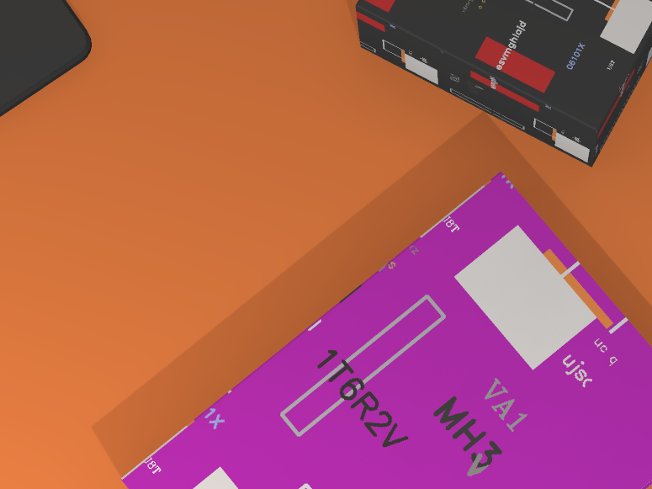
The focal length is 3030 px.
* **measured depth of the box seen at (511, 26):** 4.5 ft
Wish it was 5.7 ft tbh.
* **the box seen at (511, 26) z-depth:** 4.5 ft
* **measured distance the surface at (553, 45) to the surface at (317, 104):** 0.4 ft
